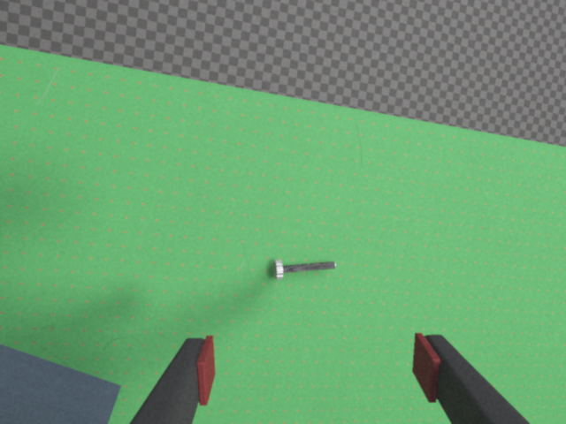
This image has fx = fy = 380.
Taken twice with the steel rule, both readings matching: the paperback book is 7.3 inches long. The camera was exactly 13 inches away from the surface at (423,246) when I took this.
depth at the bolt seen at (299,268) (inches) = 11.7
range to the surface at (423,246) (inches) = 13
